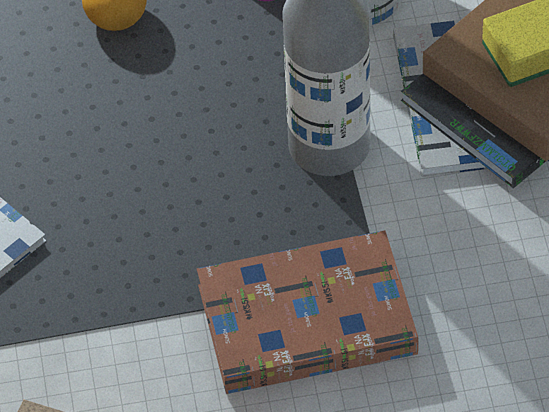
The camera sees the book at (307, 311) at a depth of 2.4 m.
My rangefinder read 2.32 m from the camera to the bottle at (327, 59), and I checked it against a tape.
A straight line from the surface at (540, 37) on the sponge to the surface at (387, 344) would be 0.32 m long.
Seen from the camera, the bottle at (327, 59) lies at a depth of 2.32 m.
